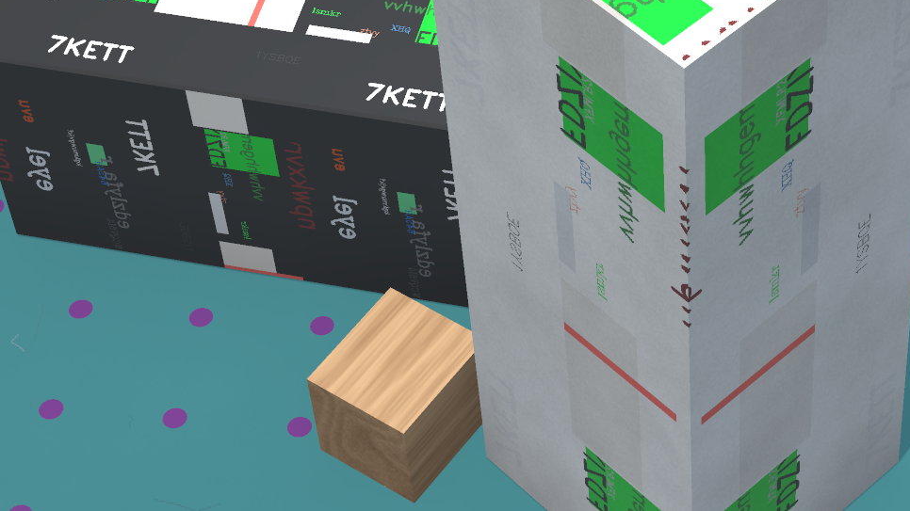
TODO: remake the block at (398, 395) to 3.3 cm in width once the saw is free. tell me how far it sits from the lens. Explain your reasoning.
True size ≈ 4.2 cm
Edges: (340, 343), (462, 446)
Size in pixels = √((462 - 340)² + (446 - 343)²) = 160 px
Focal length ≈ 2750 px
Distance from the camera = focal length × true size / size in pixels = 2750 × 4.2 / 160 = 72.2 cm
